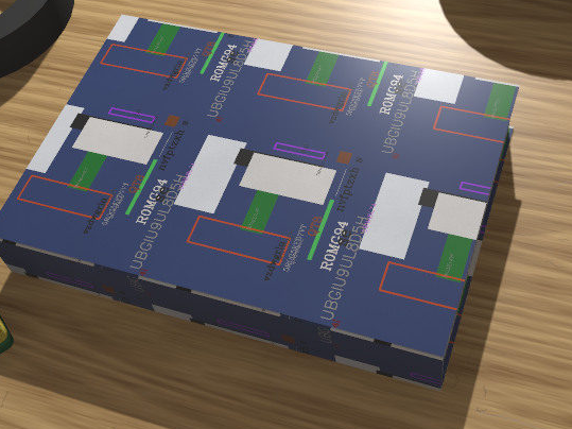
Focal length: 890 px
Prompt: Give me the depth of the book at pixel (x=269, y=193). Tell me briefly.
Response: Estimated at 14.8 inches.

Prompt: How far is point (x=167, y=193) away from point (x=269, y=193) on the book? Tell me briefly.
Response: approx 1.8 inches

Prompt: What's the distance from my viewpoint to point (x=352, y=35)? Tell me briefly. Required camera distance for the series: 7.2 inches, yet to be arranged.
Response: I'd estimate 18.3 inches.

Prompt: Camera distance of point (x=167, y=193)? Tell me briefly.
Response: 15.1 inches, roughly.

